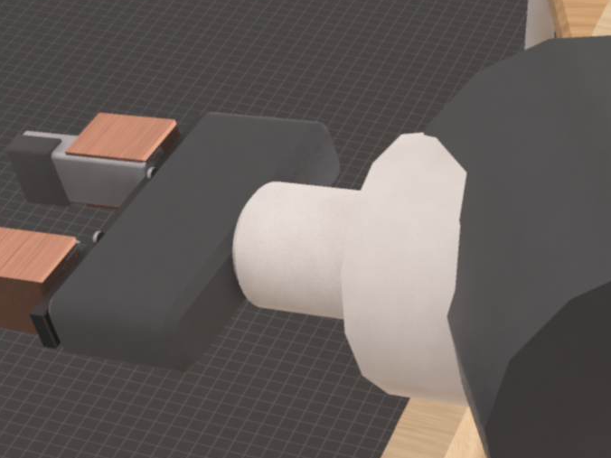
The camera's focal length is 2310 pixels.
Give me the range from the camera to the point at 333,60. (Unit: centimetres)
Looks like 278.2 cm.
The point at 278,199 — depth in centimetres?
About 71.4 cm.
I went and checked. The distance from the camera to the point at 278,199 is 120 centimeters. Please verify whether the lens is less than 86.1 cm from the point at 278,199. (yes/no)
no
